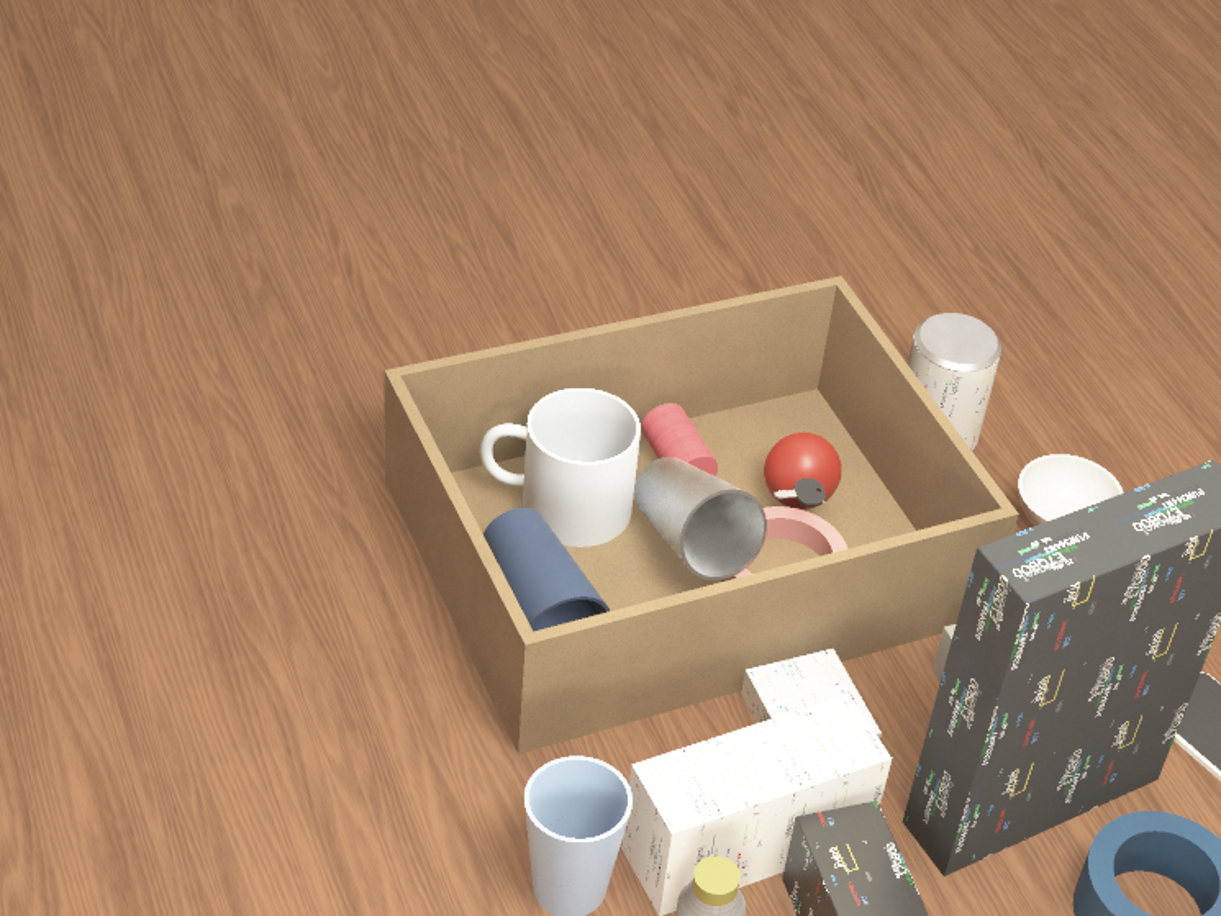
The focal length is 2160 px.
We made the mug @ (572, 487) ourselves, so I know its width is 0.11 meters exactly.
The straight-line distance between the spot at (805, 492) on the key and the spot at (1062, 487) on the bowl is 0.24 meters.
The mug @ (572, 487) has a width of 0.11 meters.
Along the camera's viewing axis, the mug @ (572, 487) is 1.62 meters out.
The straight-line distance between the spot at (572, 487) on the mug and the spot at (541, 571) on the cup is 0.09 meters.
